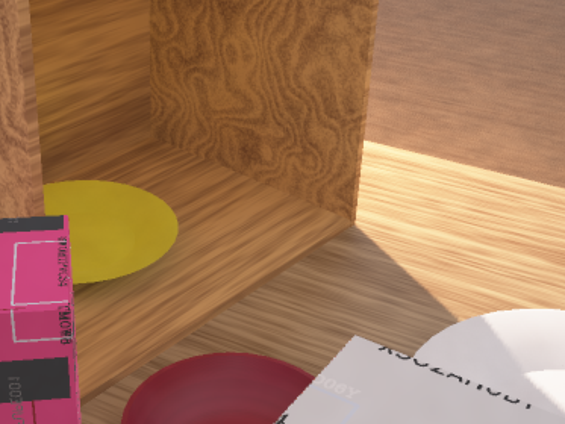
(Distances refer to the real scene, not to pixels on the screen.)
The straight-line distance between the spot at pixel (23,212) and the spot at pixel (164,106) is 37 centimetres.
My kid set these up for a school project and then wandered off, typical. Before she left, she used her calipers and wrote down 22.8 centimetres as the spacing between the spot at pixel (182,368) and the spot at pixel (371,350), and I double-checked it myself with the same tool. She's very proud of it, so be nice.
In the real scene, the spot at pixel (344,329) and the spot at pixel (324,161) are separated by 15.7 centimetres, point to point.
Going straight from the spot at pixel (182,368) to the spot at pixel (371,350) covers 22.8 centimetres.
